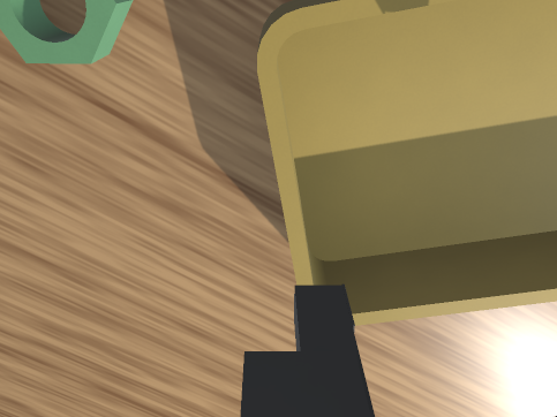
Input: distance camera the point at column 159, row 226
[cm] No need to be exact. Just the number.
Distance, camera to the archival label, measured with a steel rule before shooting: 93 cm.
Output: 21
